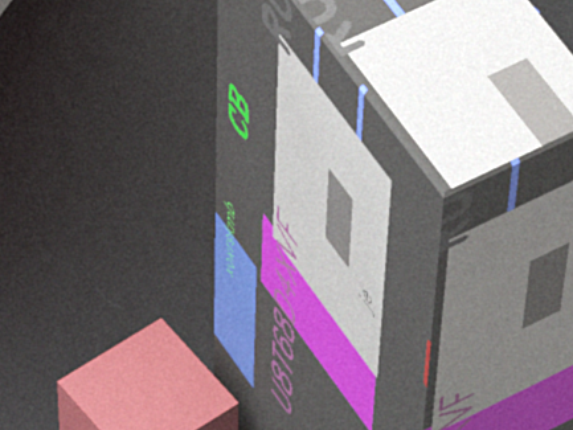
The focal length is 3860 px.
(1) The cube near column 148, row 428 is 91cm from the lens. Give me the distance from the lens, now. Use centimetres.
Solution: 91
